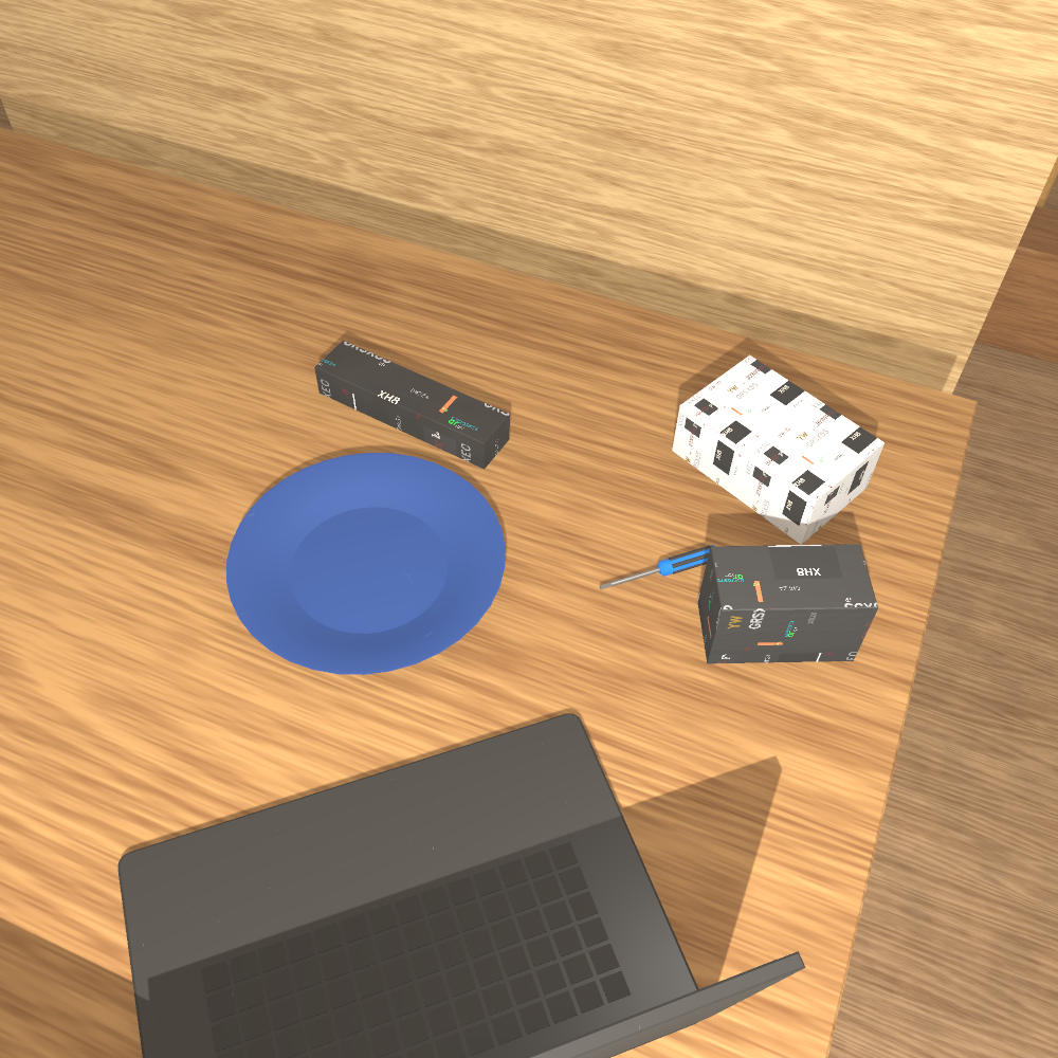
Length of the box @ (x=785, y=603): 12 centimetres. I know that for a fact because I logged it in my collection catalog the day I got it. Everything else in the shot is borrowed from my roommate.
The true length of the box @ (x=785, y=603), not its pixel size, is 12 centimetres.
